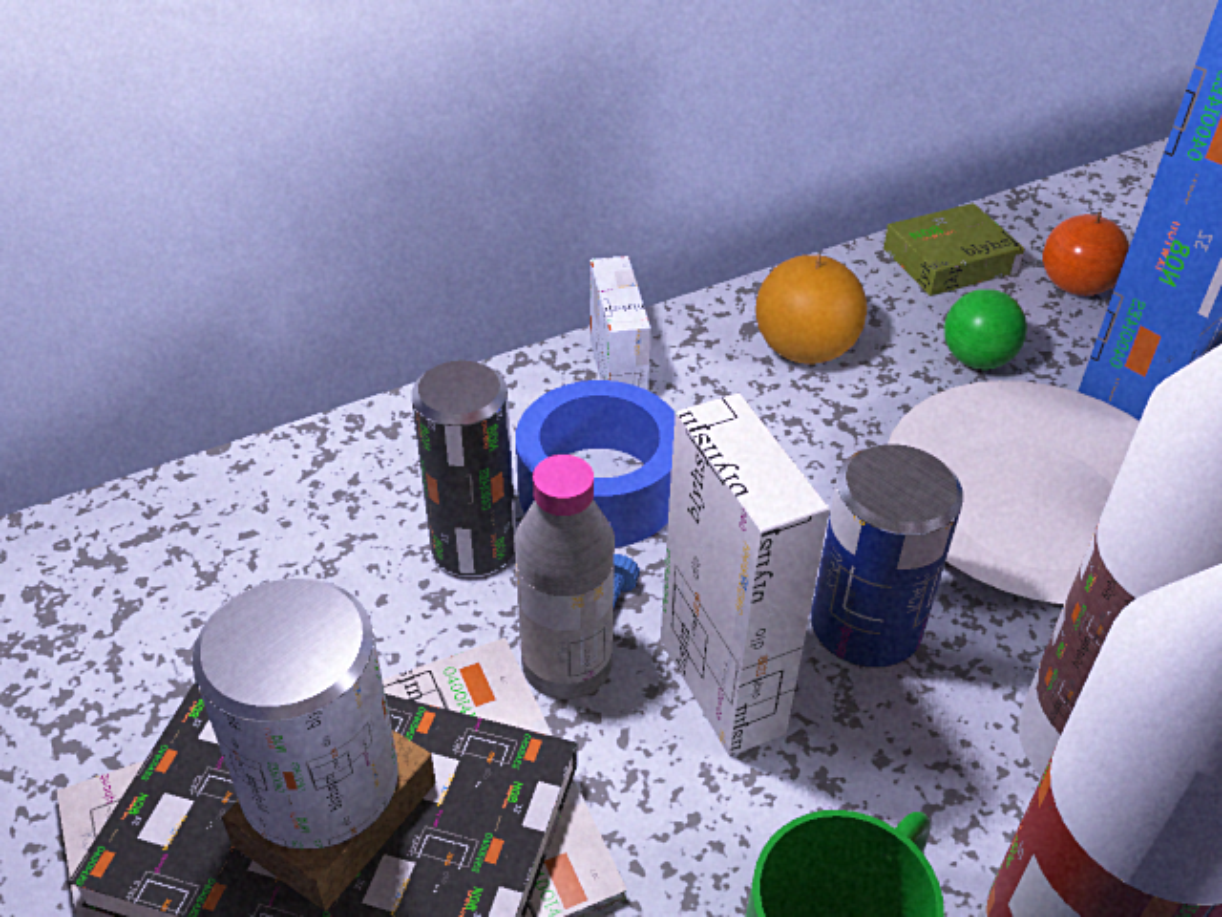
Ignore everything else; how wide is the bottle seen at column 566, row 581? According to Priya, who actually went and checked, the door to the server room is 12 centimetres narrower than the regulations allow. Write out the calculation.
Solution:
Depth ≈ 65.6 cm
Opposite edges: (516, 576), (613, 576)
Size in the image = 613 − 516 = 97 px
Focal length ≈ 1270 px
Real size = depth × size in the image / focal length = 65.6 × 97 / 1270 = 5.0 cm
